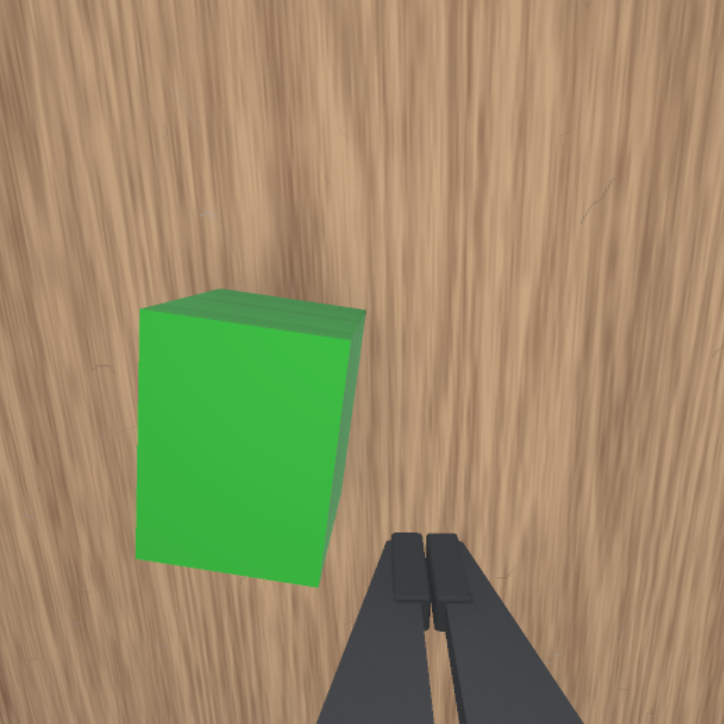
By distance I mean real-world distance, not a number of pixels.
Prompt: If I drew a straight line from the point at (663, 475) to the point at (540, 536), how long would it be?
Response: Roughly 5.5 cm.

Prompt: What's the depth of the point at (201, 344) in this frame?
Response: About 13.2 cm.

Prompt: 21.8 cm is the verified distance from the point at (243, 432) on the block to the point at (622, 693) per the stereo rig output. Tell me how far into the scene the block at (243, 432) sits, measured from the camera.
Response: It's 13.8 cm away.

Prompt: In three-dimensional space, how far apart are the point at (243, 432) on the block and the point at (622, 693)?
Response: 21.8 cm

